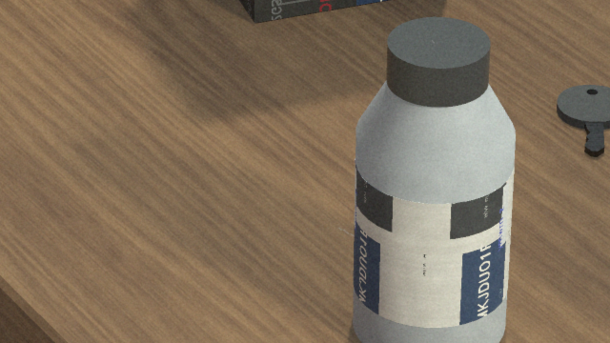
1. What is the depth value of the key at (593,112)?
953mm
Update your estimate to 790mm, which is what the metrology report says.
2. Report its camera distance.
790mm
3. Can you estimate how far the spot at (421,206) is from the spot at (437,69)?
35mm
